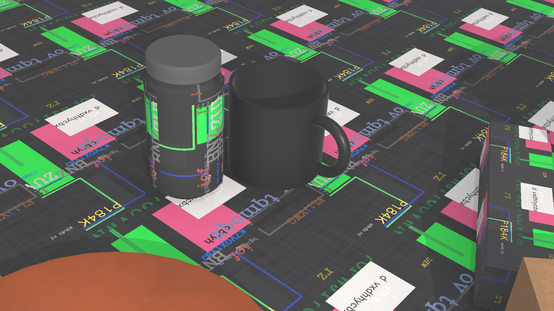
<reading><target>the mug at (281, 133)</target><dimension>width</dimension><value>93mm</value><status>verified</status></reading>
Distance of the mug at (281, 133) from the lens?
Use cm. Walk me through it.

Physical size = 9.3 cm (from the question)
Edges: (228, 125), (339, 125)
Apparent size = 339 - 228 = 111 px
Focal length ≈ 720 px
Depth = focal length * physical size / apparent size = 720 * 9.3 / 111 = 60.3 cm
